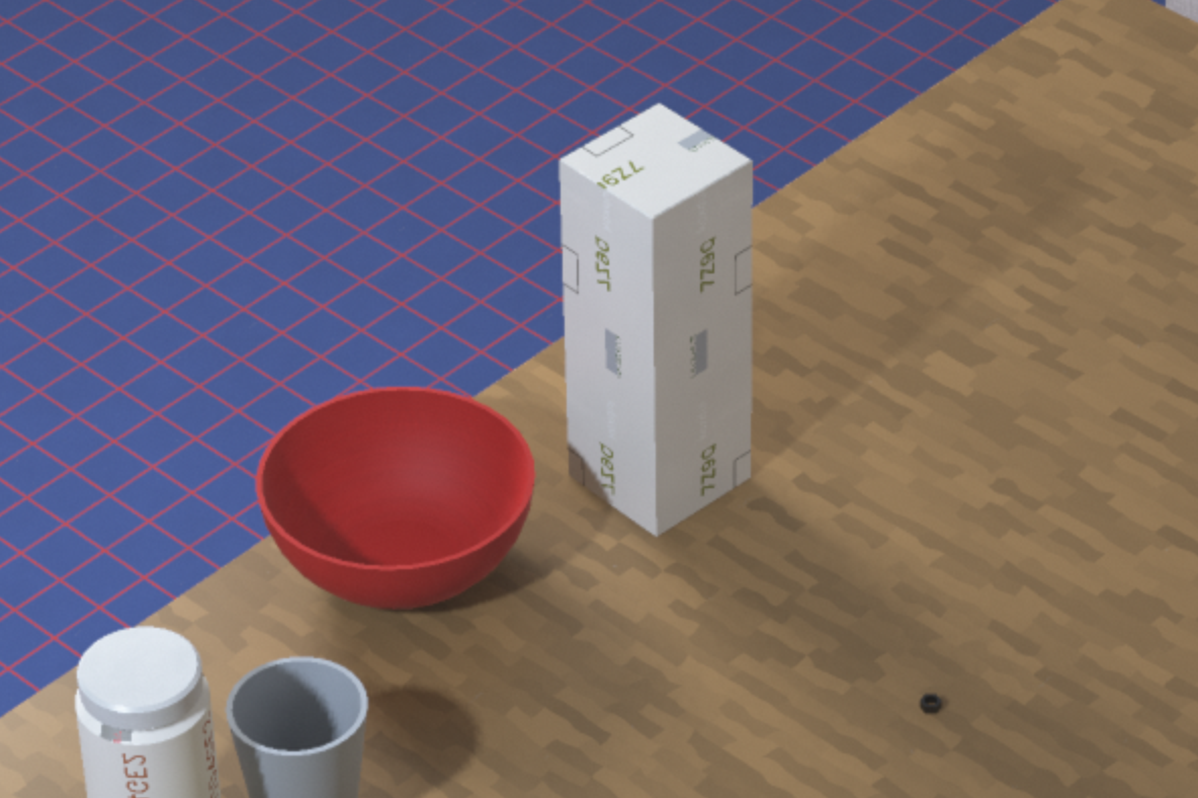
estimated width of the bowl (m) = 0.14
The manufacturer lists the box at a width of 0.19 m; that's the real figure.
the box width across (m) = 0.19
